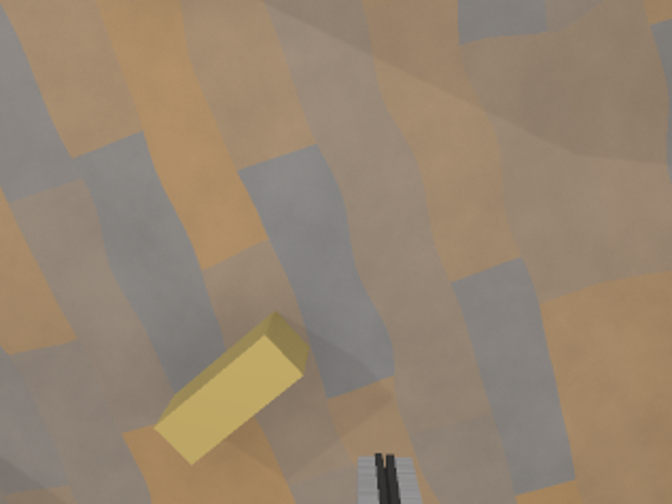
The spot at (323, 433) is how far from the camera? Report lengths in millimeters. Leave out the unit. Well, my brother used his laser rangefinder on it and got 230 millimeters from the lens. 230
